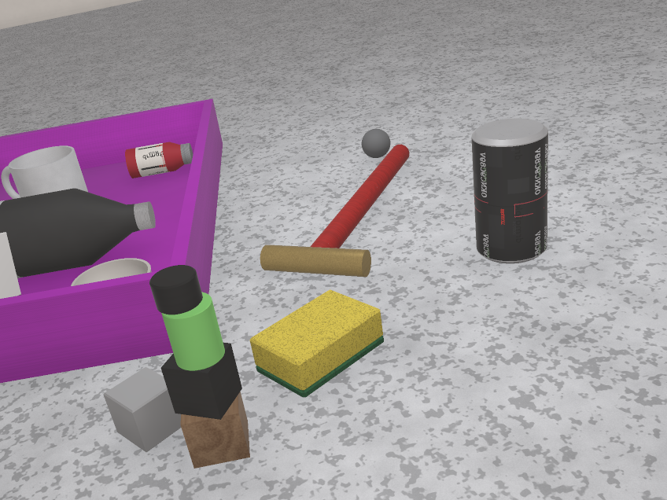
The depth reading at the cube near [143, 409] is 48.5cm.
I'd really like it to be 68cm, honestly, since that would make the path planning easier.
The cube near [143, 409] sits 48.5cm from the camera.
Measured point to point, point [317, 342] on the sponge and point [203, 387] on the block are 11.4cm apart.
